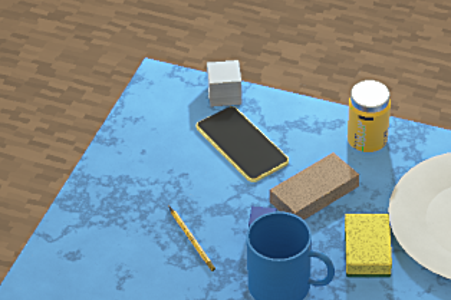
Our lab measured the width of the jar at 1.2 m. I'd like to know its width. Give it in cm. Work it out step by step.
1.2 m can't be right, so I'll go by the picture.
Depth: about 204.0 cm
Edge pixels: (348, 114), (388, 118)
Apparent size = sqrt((388 - 348)^2 + (118 - 114)^2) = 40 px
Focal length: about 1330 px
Actual size = depth * apparent size / focal length = 204.0 * 40 / 1330 = 6.1 cm
